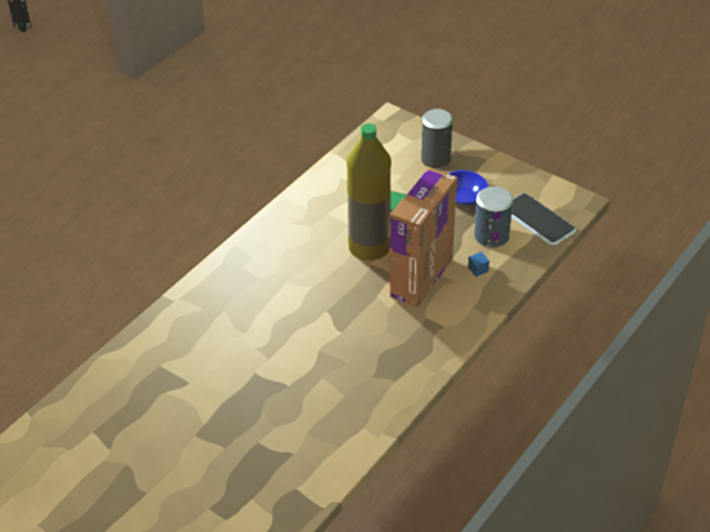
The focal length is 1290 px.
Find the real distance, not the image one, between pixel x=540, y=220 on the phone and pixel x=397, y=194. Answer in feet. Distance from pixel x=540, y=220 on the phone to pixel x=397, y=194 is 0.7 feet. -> 0.7 feet
